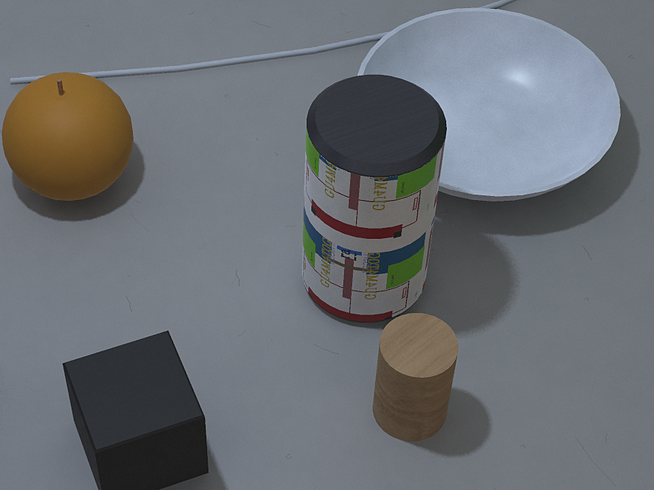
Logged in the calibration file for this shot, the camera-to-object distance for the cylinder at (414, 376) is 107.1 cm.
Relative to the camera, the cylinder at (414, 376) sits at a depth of 107.1 cm.
